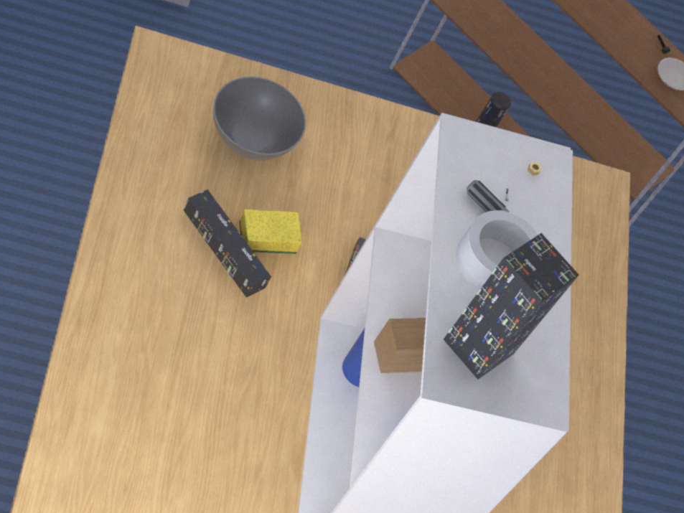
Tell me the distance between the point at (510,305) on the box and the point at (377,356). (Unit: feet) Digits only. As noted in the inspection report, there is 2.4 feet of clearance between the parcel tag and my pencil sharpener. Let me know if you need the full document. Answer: 1.6
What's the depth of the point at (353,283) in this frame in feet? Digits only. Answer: 8.8
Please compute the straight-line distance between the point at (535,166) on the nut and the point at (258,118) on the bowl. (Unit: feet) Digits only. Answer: 2.6
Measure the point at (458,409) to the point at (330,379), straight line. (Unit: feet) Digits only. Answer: 2.2
